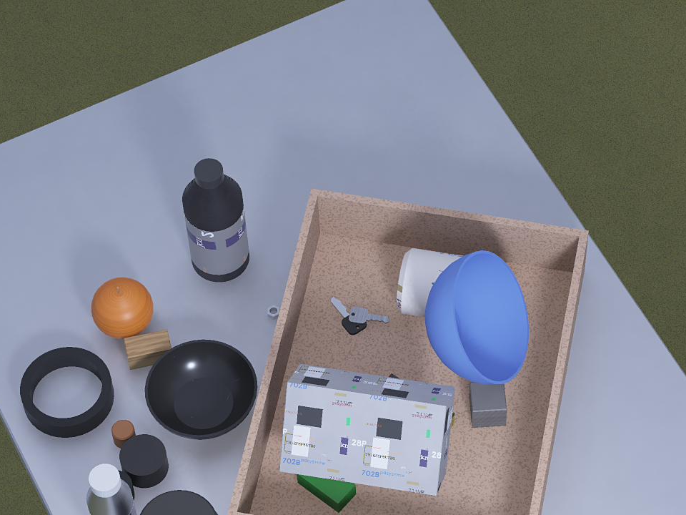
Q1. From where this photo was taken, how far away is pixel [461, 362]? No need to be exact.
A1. Roughly 2.3 m.

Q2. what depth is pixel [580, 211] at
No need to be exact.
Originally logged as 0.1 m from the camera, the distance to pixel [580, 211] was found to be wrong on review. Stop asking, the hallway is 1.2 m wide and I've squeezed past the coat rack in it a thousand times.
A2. 3.7 m, roughly.

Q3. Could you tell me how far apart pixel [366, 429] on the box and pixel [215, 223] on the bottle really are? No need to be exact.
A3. Just about 0.3 m.

